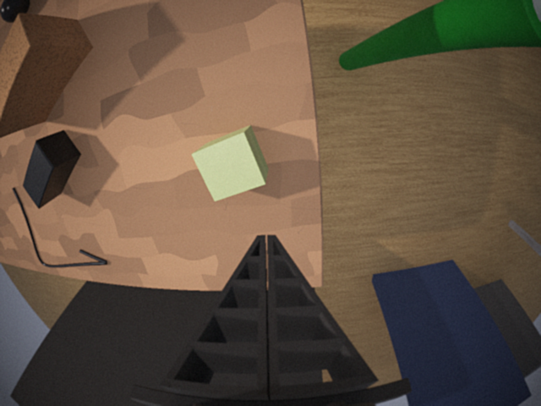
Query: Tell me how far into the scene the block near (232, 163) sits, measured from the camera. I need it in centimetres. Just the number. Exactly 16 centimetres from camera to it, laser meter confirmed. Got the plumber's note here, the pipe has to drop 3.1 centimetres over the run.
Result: 16
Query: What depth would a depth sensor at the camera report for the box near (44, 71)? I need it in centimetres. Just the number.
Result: 11.6
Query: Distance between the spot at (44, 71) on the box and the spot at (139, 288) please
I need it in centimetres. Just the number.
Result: 78.8
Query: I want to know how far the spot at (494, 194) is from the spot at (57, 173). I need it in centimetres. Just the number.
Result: 195
